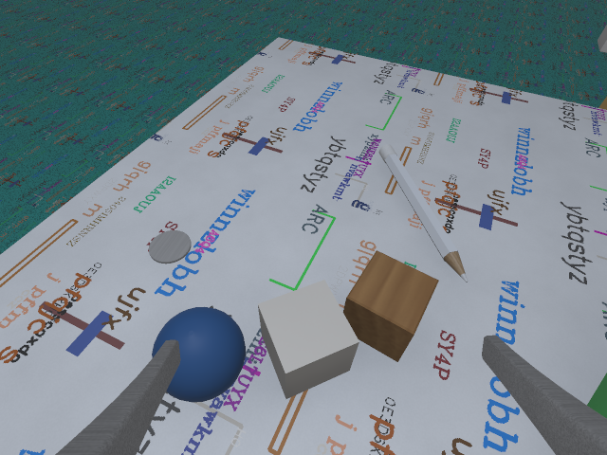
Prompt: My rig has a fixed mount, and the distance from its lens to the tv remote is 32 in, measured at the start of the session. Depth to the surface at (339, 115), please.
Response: around 12.9 in

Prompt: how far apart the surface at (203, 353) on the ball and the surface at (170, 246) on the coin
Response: around 3.8 in

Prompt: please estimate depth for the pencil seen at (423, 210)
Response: around 9.4 in

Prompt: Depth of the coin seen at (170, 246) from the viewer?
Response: around 8.8 in

